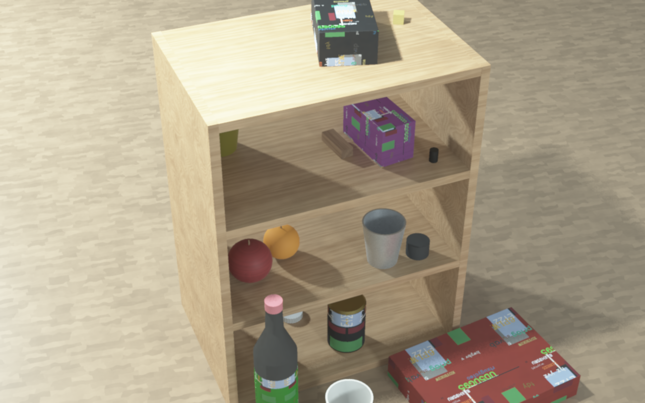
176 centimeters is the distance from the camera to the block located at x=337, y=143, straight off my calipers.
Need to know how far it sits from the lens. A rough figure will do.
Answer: 176 centimeters
